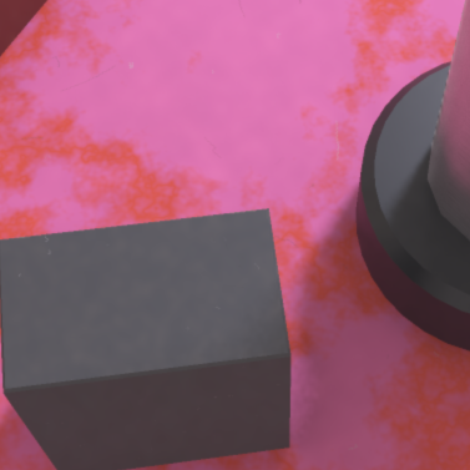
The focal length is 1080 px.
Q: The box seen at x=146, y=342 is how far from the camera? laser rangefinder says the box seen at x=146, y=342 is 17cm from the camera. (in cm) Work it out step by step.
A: Depth ≈ 17.0 cm (your figure)
So the depth is 17.0 cm.
